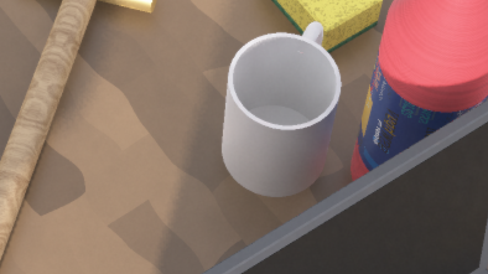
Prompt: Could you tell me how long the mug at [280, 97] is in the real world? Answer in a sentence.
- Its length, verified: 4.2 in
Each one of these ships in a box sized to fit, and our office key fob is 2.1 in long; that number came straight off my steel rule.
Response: The answer is 4.2 in.

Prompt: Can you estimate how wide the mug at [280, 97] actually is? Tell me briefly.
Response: 2.6 in

